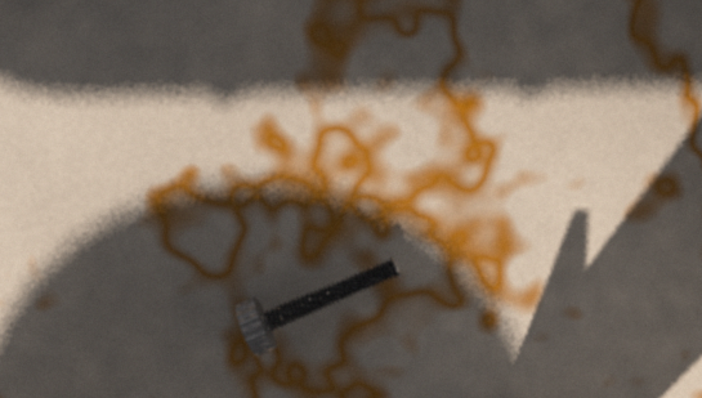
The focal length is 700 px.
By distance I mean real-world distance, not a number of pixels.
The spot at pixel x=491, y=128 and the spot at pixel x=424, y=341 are 0.029 metres apart.
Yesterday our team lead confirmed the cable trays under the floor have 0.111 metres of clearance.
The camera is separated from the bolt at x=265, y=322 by 0.087 metres.
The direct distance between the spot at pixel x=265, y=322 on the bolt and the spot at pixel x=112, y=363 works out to 0.023 metres.
